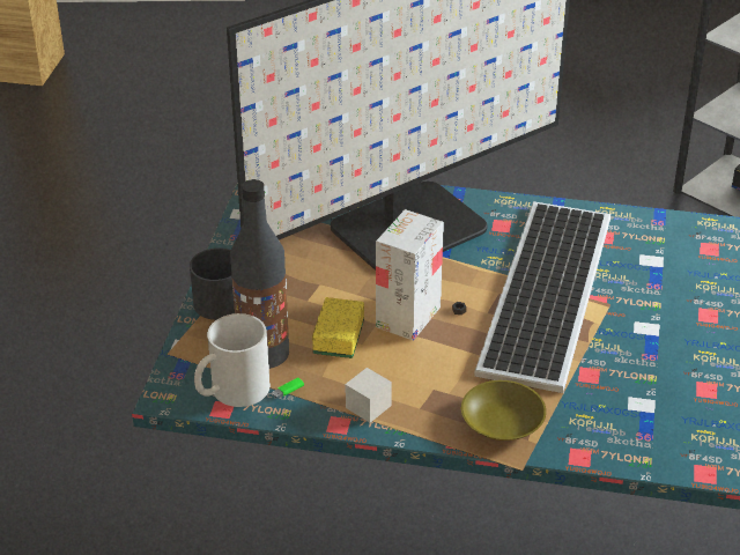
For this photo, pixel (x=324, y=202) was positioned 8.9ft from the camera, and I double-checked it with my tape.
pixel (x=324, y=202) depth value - 8.9ft
